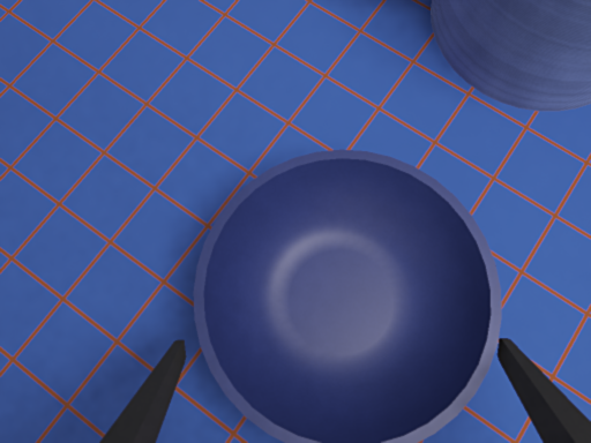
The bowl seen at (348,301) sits 16.7 cm from the camera.
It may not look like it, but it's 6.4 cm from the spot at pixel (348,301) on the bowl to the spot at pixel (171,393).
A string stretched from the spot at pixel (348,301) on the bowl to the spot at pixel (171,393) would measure 6.4 cm.
